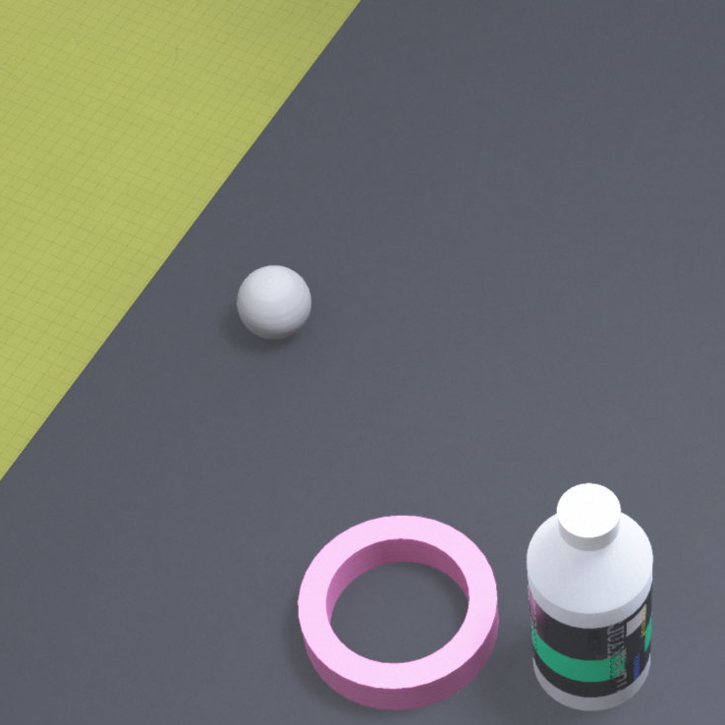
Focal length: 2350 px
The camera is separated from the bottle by 113.8 centimetres.
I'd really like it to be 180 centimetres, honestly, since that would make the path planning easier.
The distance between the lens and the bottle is 113.8 centimetres.
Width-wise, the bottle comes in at 6.1 centimetres.
